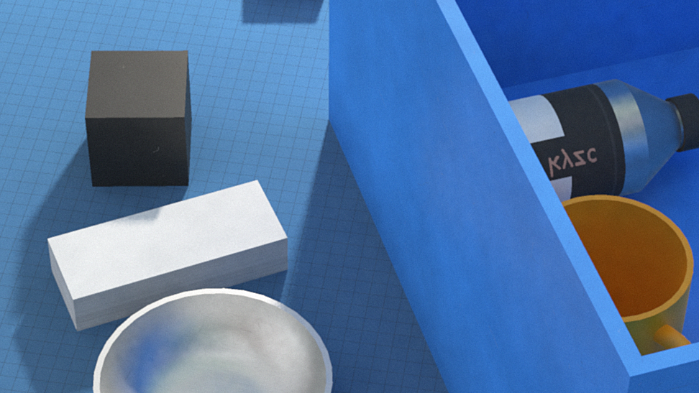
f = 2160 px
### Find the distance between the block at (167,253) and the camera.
110.2 cm

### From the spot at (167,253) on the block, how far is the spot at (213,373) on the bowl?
7 cm

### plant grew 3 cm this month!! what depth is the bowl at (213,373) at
107.4 cm

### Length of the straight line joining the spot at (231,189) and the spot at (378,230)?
8.1 cm

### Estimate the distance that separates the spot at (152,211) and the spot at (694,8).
33.5 cm

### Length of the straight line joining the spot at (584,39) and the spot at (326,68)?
14.8 cm

